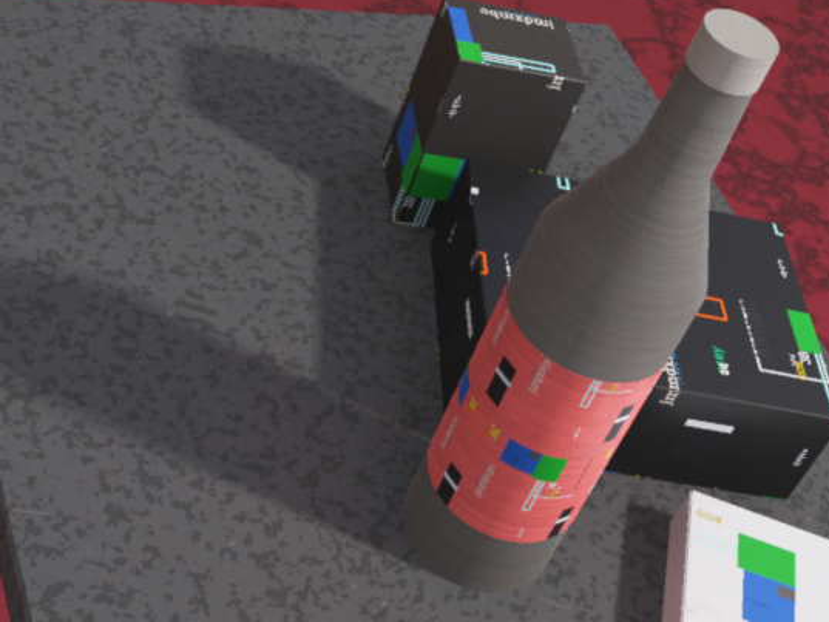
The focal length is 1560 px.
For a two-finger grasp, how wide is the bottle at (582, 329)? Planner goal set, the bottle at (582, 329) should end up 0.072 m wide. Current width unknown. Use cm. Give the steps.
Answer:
Distance from the camera ≈ 64.1 cm
Edges: (518, 258), (680, 339)
Apparent size = sqrt((680 - 518)^2 + (339 - 258)^2) = 181 px
Real size = distance from the camera * apparent size / focal length = 64.1 * 181 / 1560 = 7.4 cm
